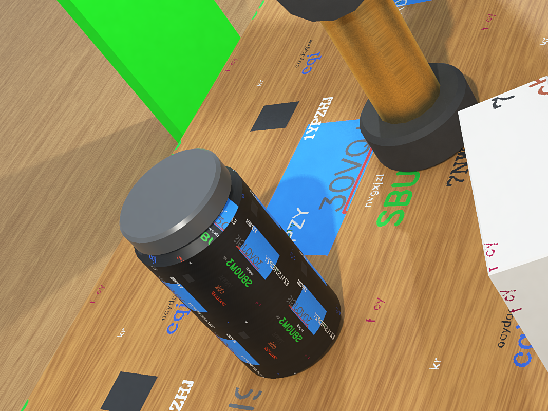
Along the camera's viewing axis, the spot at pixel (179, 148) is 32.3 inches out.
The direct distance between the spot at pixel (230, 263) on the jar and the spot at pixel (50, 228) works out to 72.3 inches.
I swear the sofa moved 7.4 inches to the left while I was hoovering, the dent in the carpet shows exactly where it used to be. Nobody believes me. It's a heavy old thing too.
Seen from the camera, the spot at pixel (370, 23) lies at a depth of 22 inches.
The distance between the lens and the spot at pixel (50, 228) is 88.5 inches.
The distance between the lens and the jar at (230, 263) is 19.4 inches.
